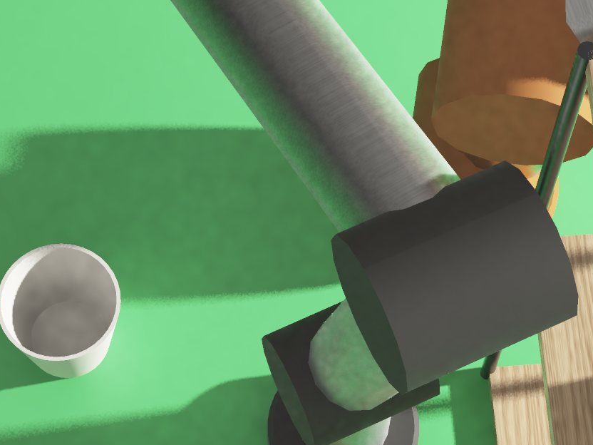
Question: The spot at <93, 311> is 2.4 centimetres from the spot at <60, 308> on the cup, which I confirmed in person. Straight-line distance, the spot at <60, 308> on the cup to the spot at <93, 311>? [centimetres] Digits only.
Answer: 2.4

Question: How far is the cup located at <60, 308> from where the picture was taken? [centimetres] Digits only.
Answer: 156.2

